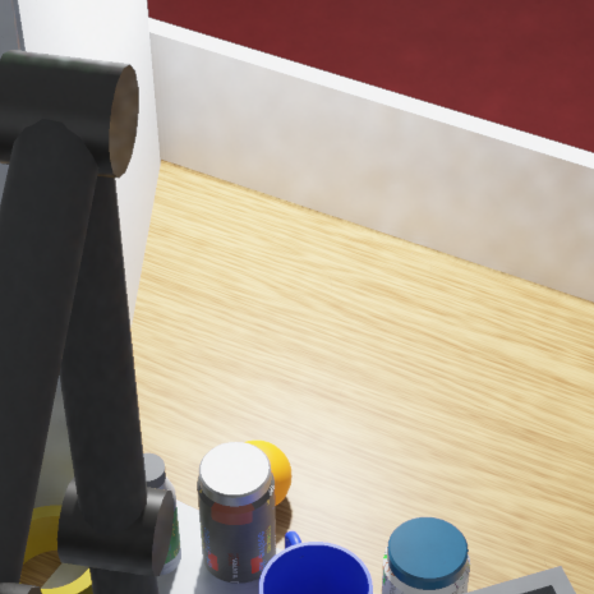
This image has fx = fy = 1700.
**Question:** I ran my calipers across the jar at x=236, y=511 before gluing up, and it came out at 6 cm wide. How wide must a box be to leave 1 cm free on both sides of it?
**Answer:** 8 cm.

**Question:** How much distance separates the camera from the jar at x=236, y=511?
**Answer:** About 134 cm.

